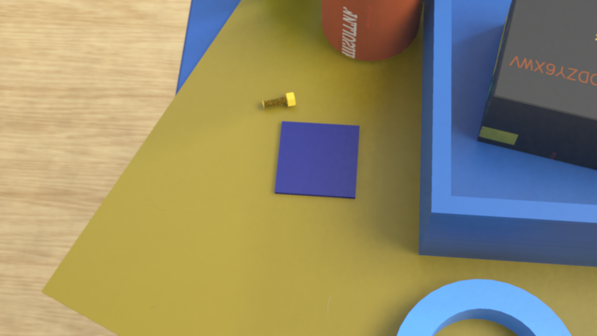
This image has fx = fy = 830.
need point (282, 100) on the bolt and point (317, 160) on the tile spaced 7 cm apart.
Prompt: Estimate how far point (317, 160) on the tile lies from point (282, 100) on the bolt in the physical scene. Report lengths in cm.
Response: 5.3

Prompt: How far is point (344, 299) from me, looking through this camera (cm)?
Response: 54

